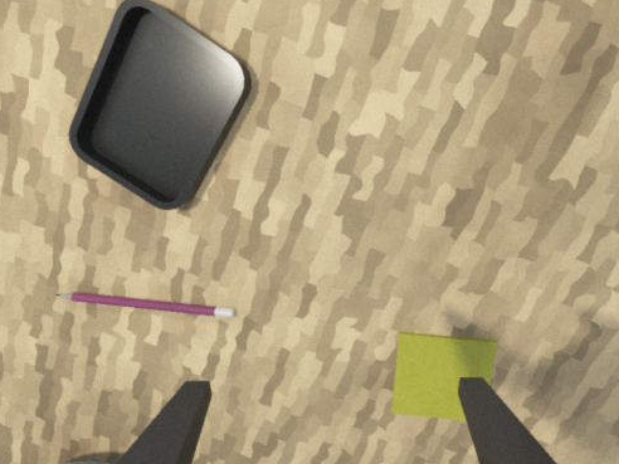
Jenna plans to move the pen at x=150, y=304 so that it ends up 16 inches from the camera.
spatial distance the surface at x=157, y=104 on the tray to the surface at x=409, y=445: 12.5 inches
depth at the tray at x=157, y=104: 11.7 inches
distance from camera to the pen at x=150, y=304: 13.3 inches
